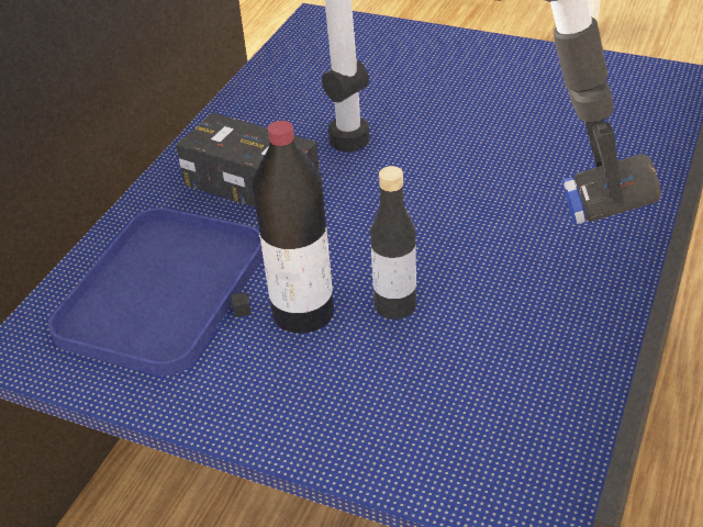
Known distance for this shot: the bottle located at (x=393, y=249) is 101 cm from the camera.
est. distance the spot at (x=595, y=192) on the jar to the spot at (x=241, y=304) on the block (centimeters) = 40
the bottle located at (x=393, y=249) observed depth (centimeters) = 101
